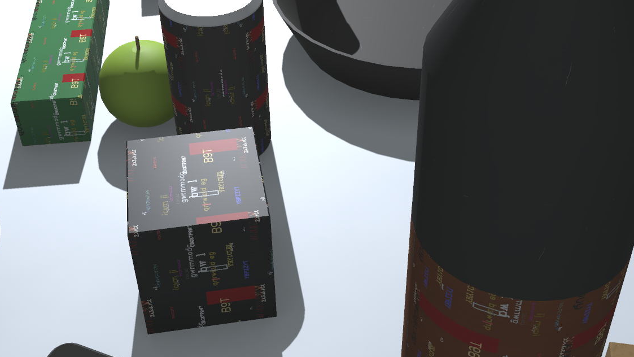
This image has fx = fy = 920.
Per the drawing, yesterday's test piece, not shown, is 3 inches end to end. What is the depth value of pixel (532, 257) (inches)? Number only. 12.7
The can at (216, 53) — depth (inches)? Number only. 22.3
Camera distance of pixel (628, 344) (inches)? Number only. 19.1
